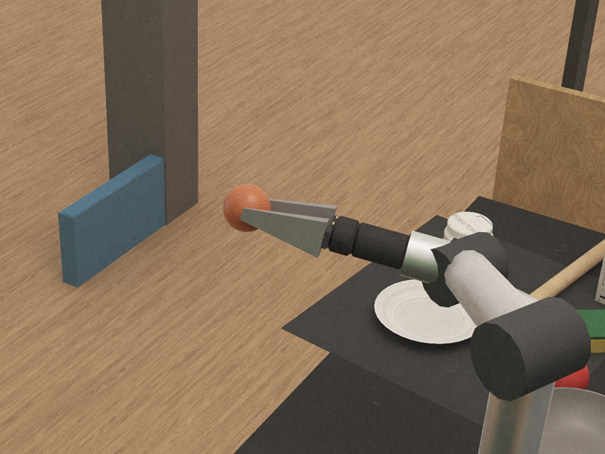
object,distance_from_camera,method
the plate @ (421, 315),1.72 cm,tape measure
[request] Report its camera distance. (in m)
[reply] 1.72 cm can't be right. It looks like about 1.72 m.
